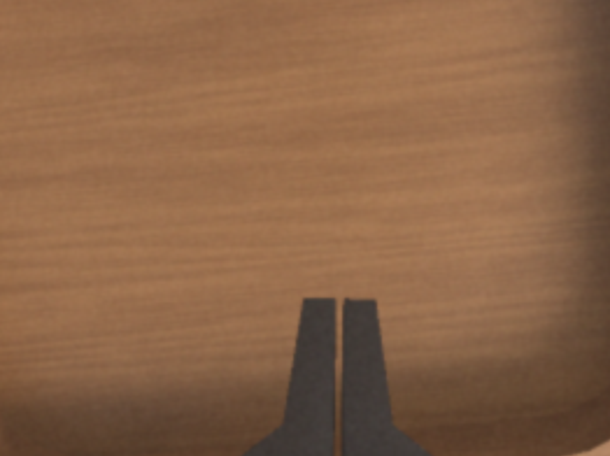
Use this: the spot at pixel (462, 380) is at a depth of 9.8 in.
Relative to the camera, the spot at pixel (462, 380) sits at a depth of 9.8 in.
